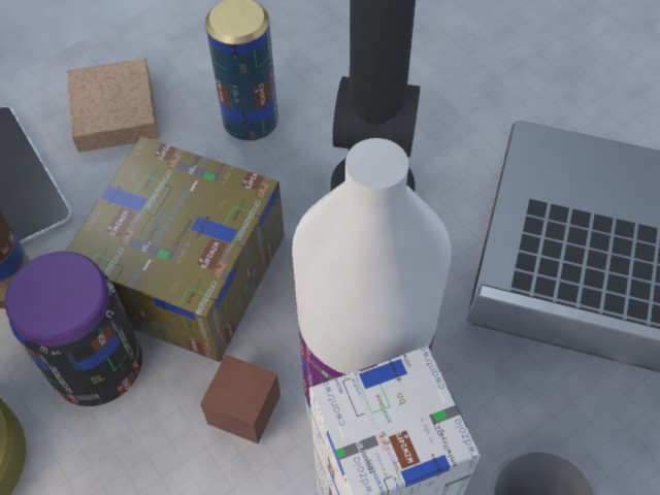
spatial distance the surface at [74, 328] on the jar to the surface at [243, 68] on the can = 11 inches
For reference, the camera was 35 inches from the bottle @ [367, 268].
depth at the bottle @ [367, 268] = 35 inches
